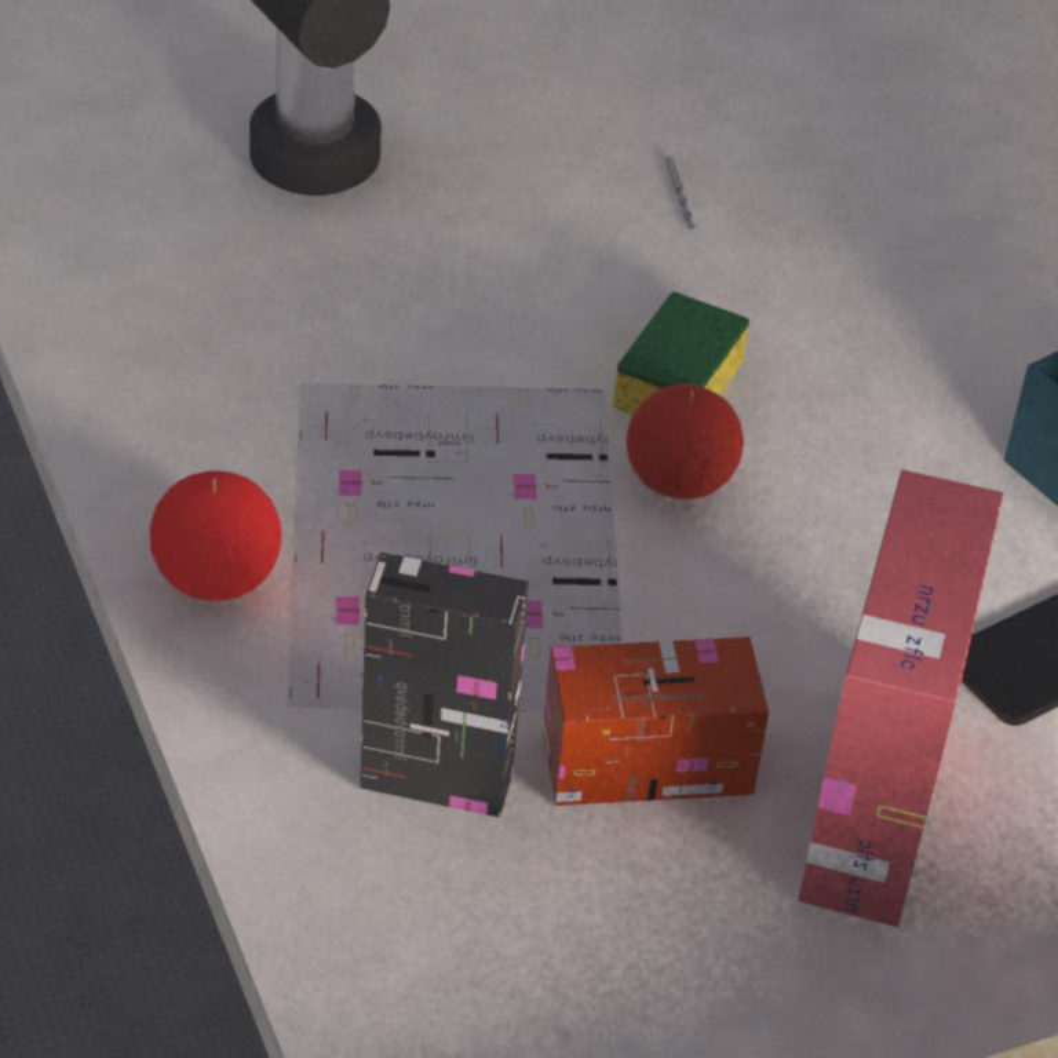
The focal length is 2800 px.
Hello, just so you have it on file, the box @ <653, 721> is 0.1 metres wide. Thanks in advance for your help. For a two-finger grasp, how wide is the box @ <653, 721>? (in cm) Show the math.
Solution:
Physical size ≈ 10.0 cm (as stated)
No estimate is needed, so the answer is 10.0 cm.
